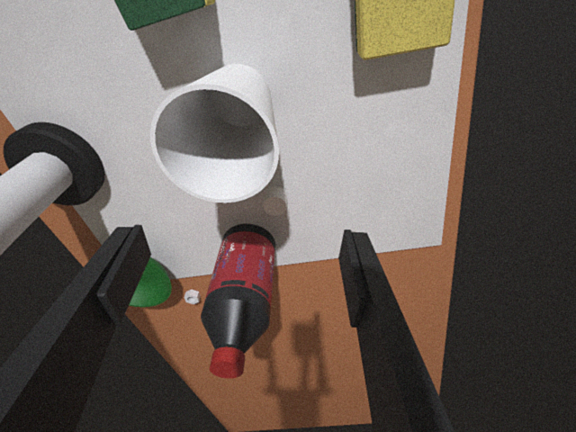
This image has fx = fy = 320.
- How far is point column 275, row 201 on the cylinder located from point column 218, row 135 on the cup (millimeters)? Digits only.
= 93
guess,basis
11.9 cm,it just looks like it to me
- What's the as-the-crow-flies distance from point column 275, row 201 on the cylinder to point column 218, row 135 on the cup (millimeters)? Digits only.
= 93
